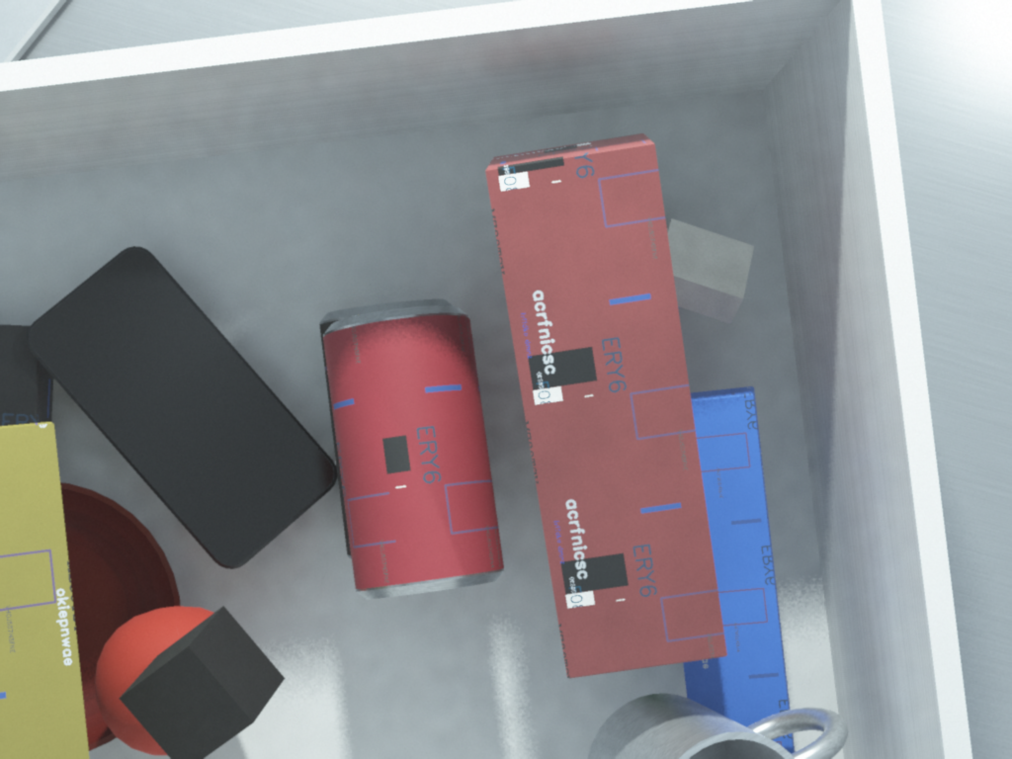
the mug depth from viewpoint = 68.2 cm.
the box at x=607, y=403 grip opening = 6.6 cm.
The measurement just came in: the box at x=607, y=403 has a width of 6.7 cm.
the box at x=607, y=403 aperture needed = 6.7 cm.
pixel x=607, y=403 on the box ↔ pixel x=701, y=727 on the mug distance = 14.2 cm.
